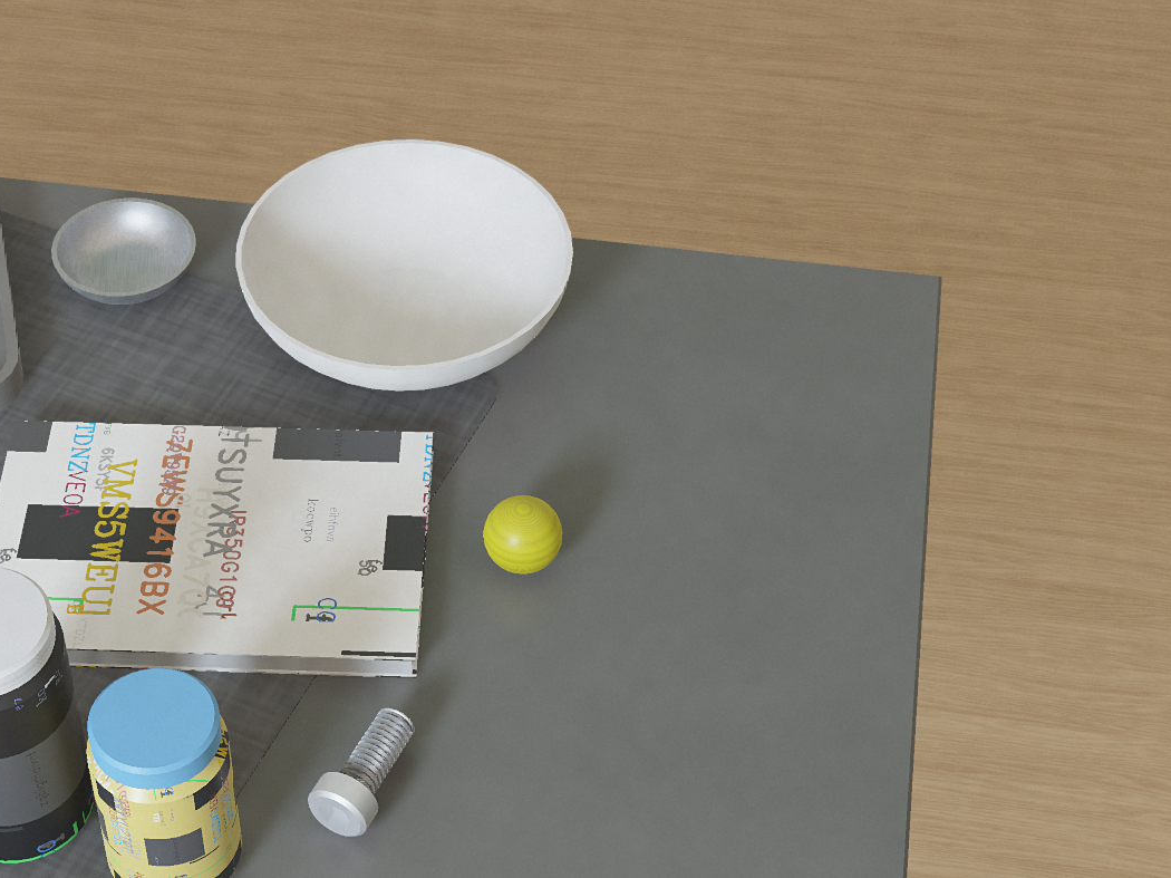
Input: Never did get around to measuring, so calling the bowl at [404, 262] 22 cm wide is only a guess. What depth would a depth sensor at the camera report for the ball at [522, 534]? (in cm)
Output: About 126.6 cm
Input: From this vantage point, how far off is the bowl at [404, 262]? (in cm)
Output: About 144.4 cm
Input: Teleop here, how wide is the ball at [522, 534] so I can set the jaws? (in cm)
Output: About 3.8 cm
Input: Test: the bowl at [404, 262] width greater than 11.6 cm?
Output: Yep
